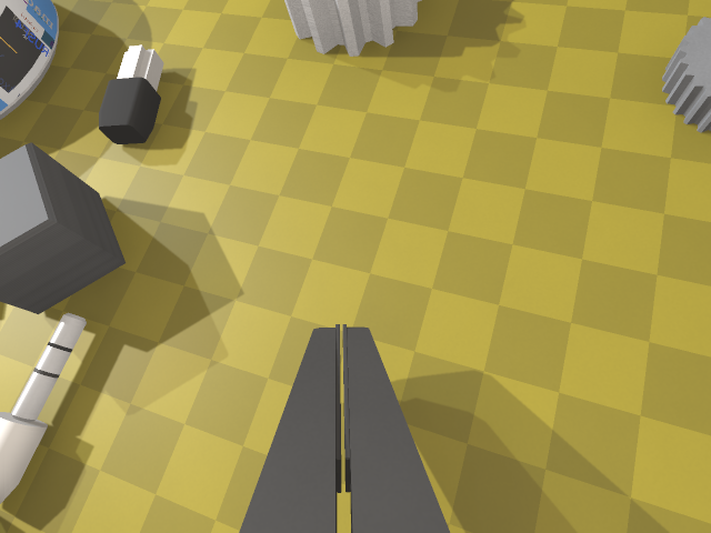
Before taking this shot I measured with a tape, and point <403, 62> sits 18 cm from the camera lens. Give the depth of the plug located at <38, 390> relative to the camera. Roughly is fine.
14 cm

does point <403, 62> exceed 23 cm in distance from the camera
no

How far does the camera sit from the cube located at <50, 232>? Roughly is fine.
14 cm

